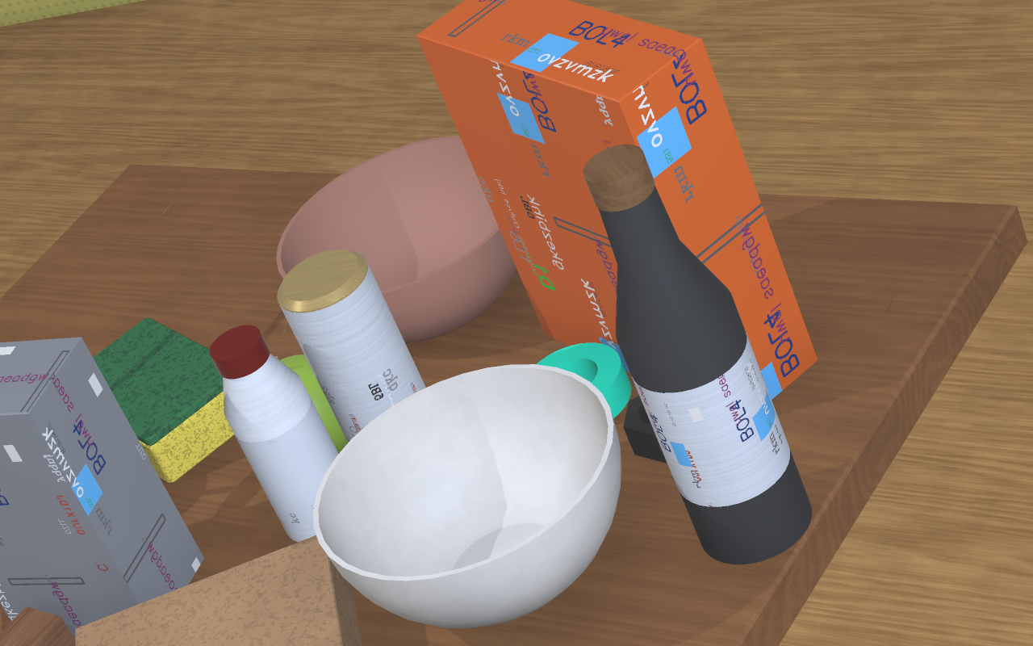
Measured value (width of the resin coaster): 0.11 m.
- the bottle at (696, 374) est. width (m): 0.06
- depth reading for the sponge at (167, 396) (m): 1.59
